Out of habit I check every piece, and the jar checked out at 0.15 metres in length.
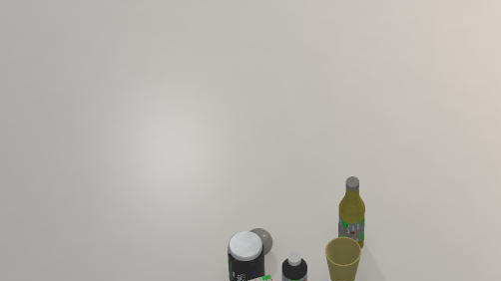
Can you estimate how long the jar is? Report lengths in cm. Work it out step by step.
Physical size = 15.0 cm (as stated)
No estimate is needed, so the answer is 15.0 cm.
